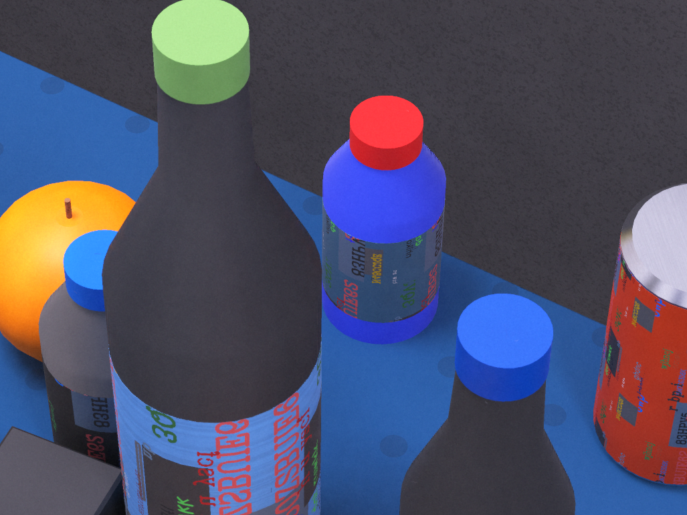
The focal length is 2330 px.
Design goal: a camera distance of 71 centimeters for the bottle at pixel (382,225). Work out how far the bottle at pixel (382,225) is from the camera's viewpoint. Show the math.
True size ≈ 5.1 cm
Opposite edges: (322, 218), (443, 221)
Size in the image = √((443 − 322)² + (221 − 218)²) = 121 px
Distance = focal length × true size ÷ size in the image = 2330 × 5.1 ÷ 121 = 98.2 cm
